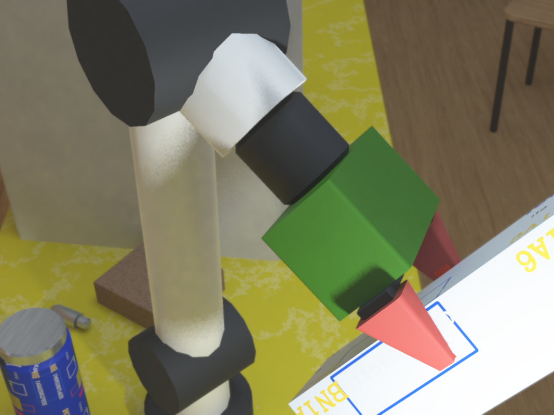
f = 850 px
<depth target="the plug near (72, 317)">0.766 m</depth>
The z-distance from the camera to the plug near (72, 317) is 0.766 m.
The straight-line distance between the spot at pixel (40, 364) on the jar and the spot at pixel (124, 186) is 0.241 m.
